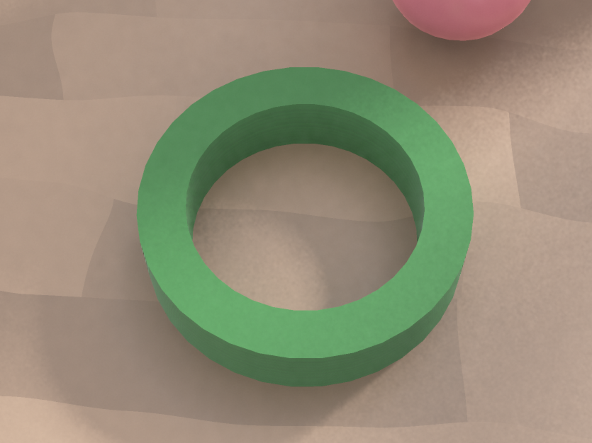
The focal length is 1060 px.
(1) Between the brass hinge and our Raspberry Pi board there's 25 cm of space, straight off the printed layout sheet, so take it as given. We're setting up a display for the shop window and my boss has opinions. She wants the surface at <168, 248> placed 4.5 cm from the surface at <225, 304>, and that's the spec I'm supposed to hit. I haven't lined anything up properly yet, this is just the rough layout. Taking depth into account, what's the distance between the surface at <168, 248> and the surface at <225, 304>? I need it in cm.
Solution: 2.7 cm
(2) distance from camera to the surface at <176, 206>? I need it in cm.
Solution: 33.8 cm
